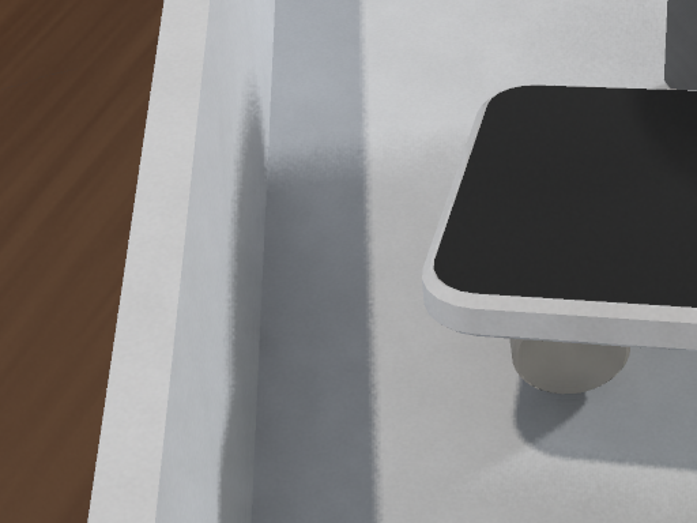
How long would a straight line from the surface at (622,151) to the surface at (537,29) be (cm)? 12.5
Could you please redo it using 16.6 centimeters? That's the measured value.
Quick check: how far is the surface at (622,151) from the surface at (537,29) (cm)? 16.6
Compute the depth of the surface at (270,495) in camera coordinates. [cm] 38.7
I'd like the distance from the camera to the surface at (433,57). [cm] 52.5
